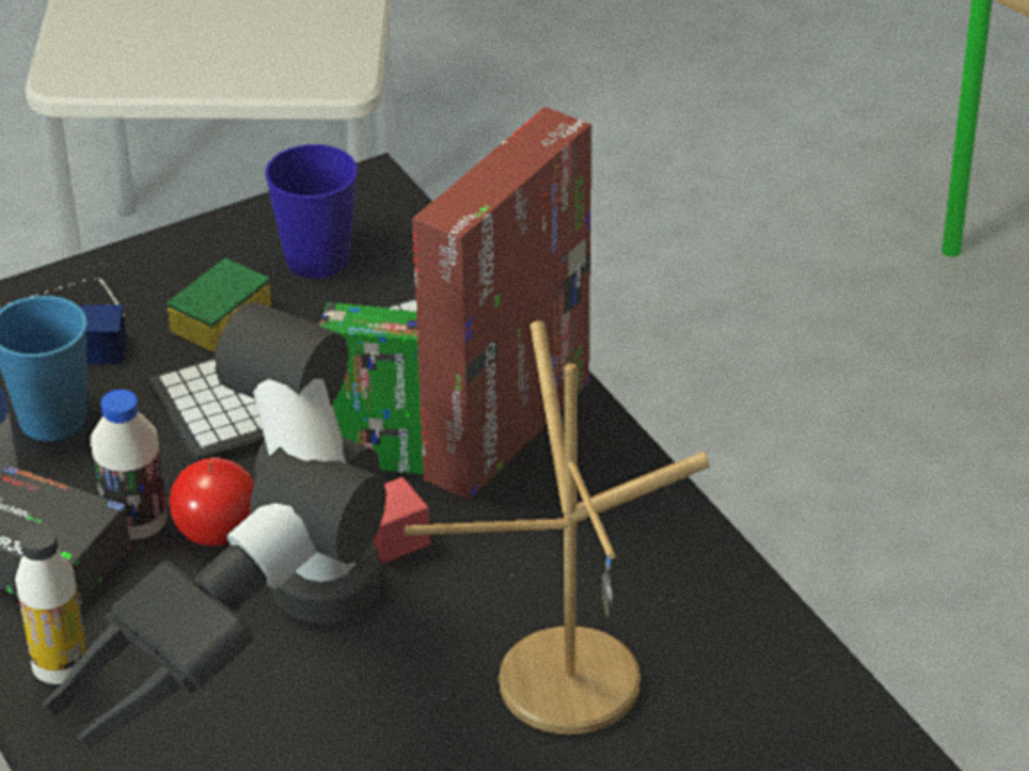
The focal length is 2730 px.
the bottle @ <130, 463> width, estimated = 0.05 meters.
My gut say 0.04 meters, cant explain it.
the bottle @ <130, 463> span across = 0.05 meters.
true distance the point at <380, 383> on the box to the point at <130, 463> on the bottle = 0.23 meters.
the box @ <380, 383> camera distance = 2.43 meters.
